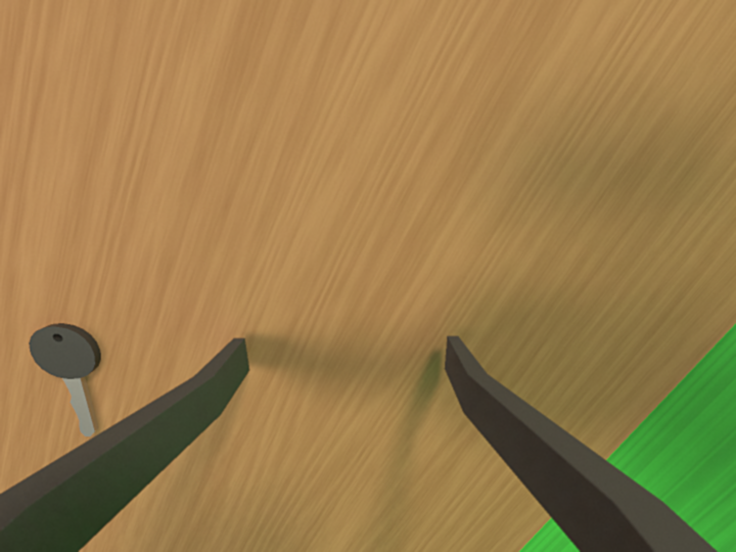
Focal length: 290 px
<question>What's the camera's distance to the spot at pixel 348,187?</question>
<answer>4.3 inches</answer>
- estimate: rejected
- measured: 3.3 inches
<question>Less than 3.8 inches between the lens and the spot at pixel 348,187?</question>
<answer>Yes</answer>
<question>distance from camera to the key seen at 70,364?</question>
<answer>3.7 inches</answer>
